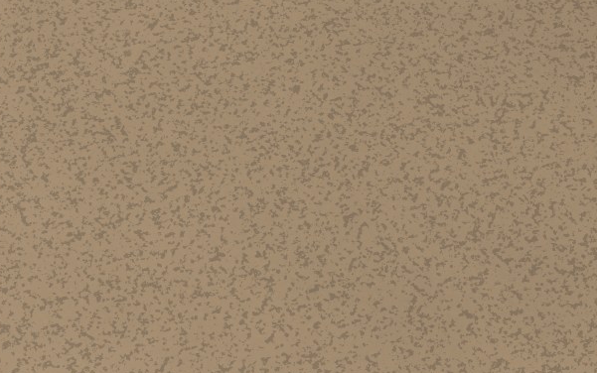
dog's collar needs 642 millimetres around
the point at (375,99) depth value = 249 millimetres.
